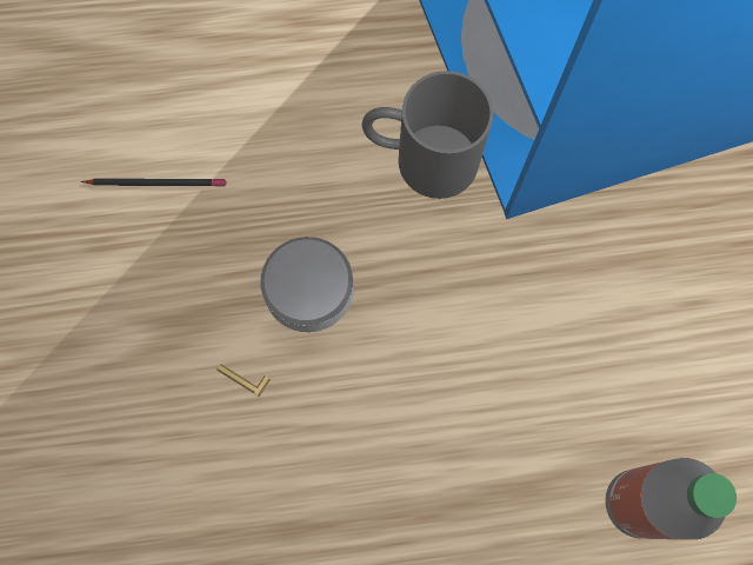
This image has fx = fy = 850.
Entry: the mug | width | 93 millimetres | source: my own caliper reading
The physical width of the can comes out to 71 millimetres.
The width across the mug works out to 93 millimetres.
